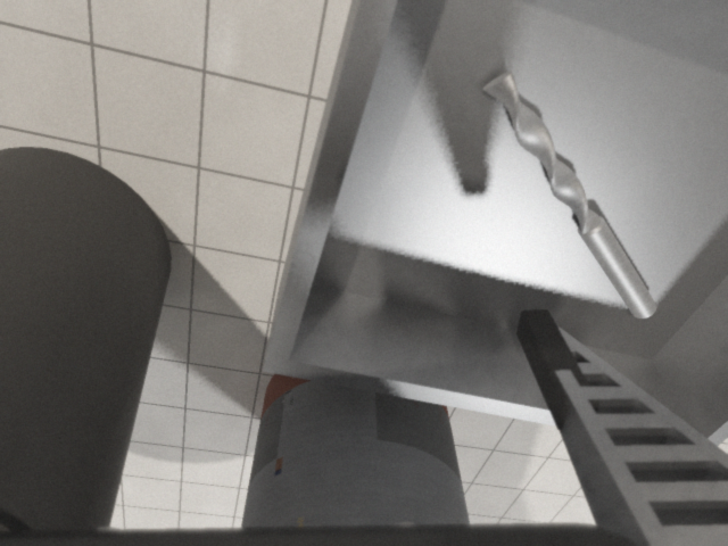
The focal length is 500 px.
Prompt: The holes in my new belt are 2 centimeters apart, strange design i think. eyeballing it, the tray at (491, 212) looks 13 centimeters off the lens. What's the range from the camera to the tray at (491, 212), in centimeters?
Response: About 13.9 centimeters.

